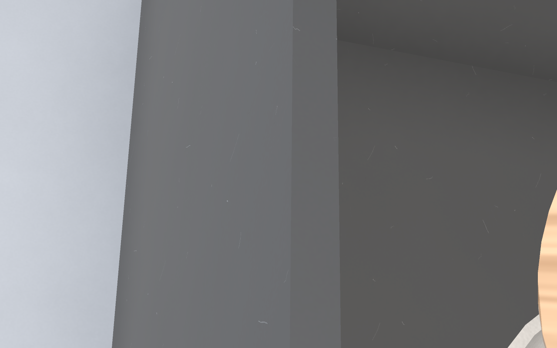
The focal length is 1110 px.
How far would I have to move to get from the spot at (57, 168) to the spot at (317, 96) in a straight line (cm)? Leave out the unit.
18.4
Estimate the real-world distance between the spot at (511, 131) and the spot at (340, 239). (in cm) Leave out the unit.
8.4
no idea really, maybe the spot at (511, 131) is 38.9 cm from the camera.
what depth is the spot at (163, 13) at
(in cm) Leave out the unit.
32.3
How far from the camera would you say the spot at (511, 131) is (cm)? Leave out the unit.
40
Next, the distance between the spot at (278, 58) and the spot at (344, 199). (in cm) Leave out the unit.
18.5
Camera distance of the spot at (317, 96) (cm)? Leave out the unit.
17.4
